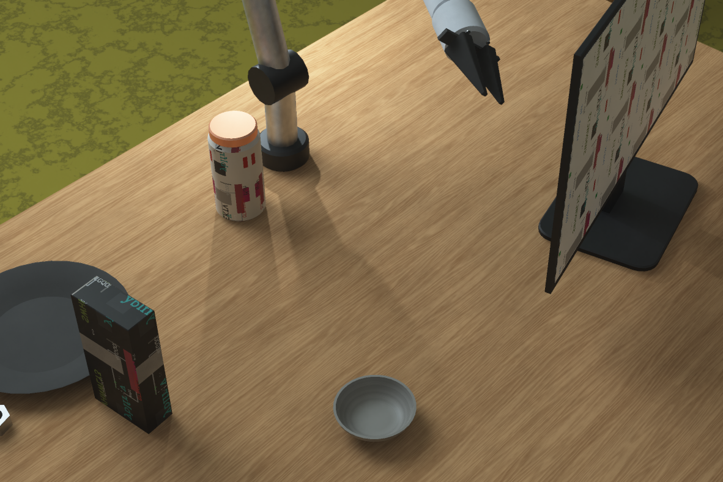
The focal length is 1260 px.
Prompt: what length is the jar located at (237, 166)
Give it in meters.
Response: 0.15 m.

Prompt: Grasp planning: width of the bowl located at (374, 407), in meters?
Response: 0.1 m.

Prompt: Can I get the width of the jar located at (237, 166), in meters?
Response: 0.07 m.

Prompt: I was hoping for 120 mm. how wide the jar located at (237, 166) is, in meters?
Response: 0.07 m.

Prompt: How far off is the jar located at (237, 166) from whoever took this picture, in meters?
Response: 1.64 m.

